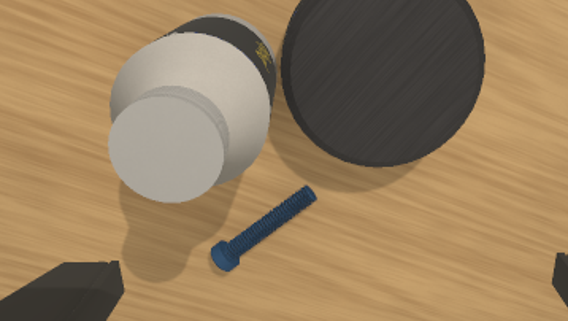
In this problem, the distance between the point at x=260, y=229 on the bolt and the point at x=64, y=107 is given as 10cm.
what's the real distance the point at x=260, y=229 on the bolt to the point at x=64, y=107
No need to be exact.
10cm.
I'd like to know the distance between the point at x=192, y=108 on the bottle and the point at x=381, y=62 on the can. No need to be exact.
Approximately 9cm.
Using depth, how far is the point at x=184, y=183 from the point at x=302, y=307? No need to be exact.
Approximately 16cm.
